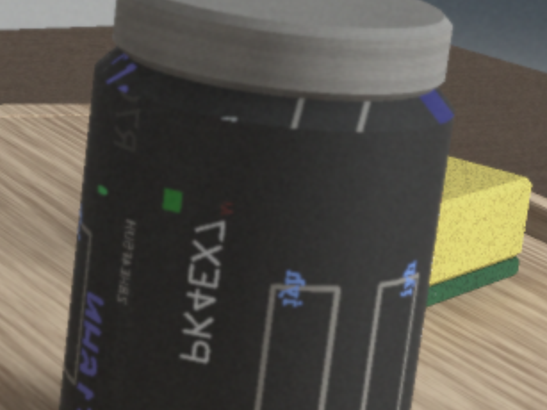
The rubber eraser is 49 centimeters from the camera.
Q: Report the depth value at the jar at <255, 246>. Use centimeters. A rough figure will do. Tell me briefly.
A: The jar at <255, 246> is at a depth of 42 centimeters.
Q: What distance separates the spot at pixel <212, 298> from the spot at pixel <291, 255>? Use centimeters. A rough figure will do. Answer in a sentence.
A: The Euclidean distance from the spot at pixel <212, 298> to the spot at pixel <291, 255> measures 2 centimeters.
